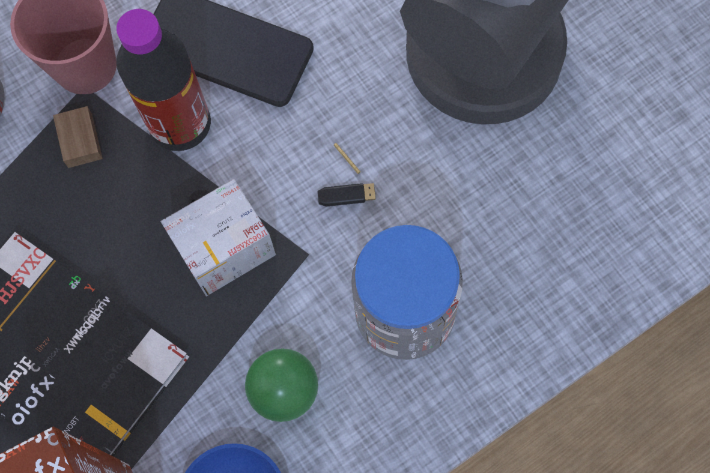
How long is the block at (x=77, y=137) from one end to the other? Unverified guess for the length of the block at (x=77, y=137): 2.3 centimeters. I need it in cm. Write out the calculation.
Depth ~ 96.4 cm
Edge pixels: (71, 110), (83, 163)
Size in the image = sqrt((83 - 71)**2 + (163 - 110)**2) = 54 px
Focal length ~ 1140 px
Physical size = depth * size in the image / focal length = 96.4 * 54 / 1140 = 4.6 cm
